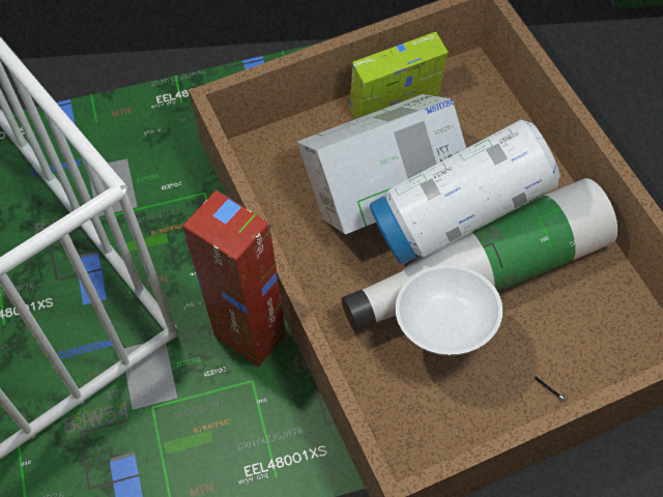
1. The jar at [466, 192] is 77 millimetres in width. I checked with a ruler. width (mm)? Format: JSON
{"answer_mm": 77}
